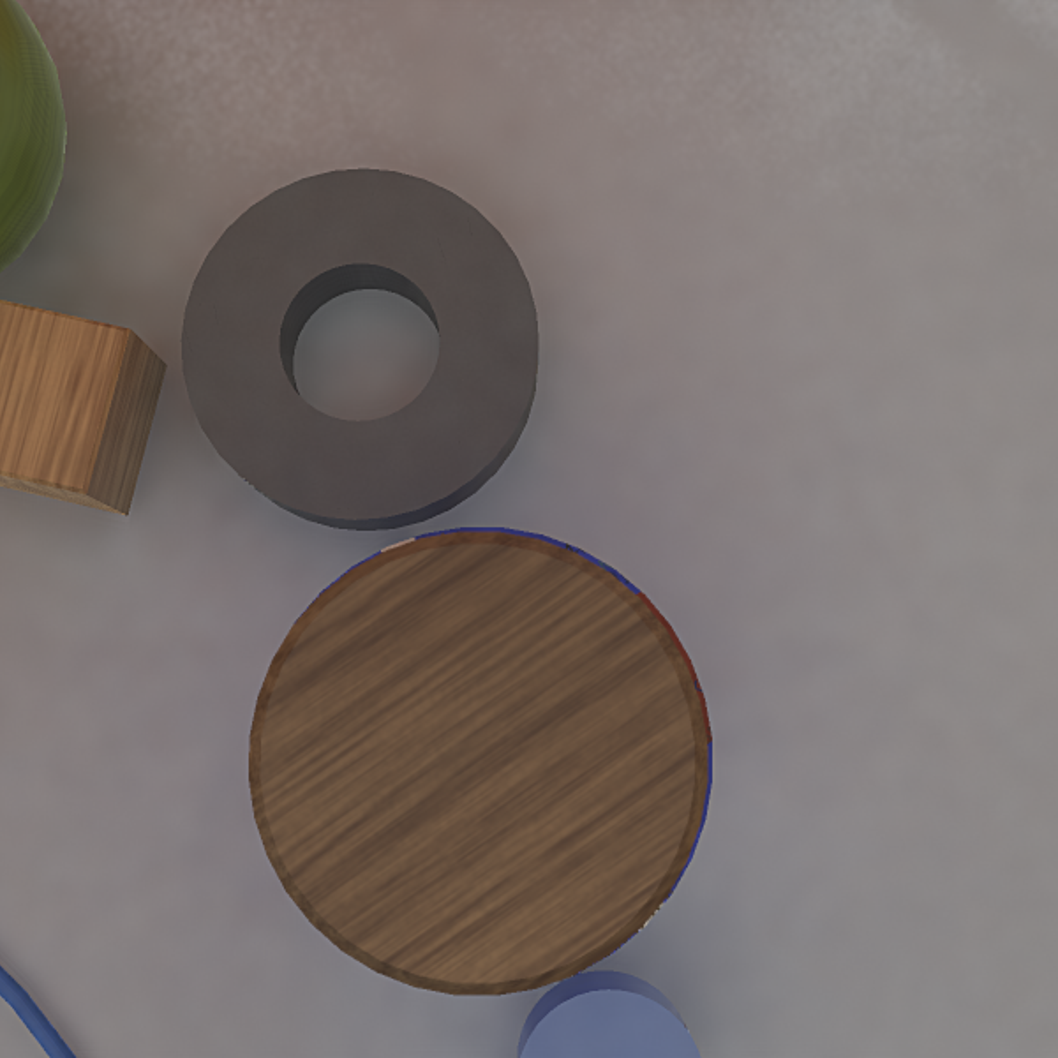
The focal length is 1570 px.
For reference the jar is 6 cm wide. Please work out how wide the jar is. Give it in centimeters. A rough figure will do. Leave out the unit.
6
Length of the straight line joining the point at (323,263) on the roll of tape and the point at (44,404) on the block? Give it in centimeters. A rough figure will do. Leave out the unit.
6
